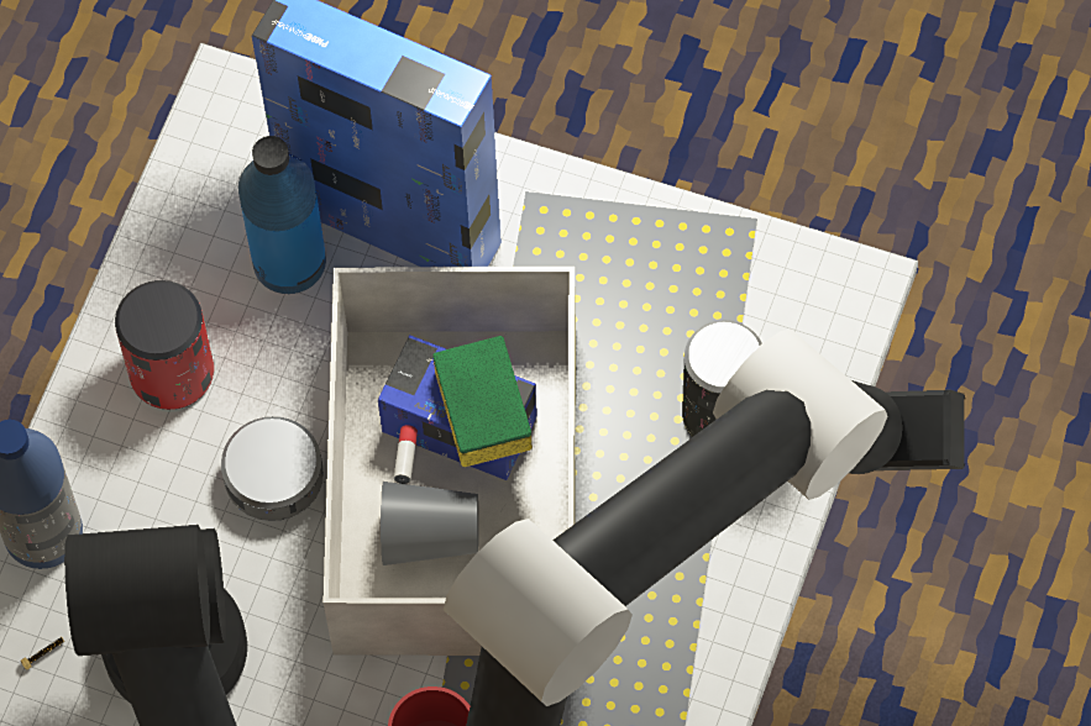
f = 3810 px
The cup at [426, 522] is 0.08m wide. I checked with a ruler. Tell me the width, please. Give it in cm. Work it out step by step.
True span ~ 8.0 cm, as given
So the width is 8.0 cm.
